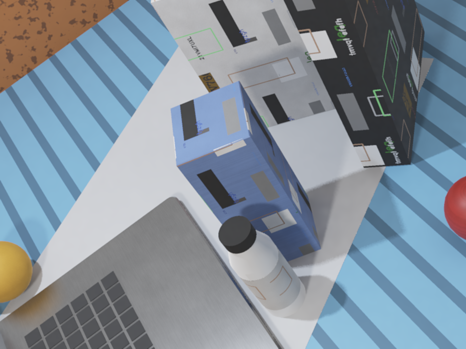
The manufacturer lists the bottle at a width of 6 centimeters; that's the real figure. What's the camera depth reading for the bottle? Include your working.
Physical span = 6.0 cm (your figure)
Opposite edges: (242, 280), (279, 251)
Span in the image = sqrt((279 - 242)^2 + (280 - 251)^2) = 47 px
Focal length: about 780 px
Distance = focal length * physical span / span in the image = 780 * 6.0 / 47 = 99.6 cm
